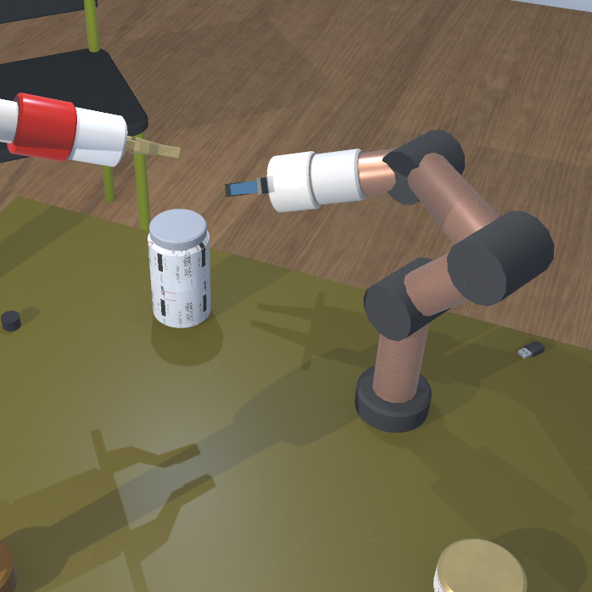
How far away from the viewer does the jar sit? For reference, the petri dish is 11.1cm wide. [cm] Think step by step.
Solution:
True size: about 7.6 cm
Endpoints: (150, 269), (210, 267)
Apparent size = sqrt((210 - 150)^2 + (269 - 267)^2) = 60 px
Focal length: about 920 px
Depth = focal length * true size / apparent size = 920 * 7.6 / 60 = 116.5 cm
